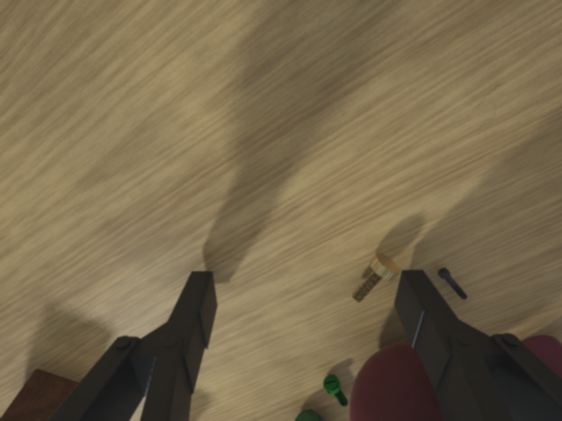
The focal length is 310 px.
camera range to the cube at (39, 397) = 16.4 cm
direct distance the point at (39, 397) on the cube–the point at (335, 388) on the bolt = 15.7 cm
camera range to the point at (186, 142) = 11 cm
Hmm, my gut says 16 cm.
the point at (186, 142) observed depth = 11 cm
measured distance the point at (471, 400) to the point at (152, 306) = 13.1 cm
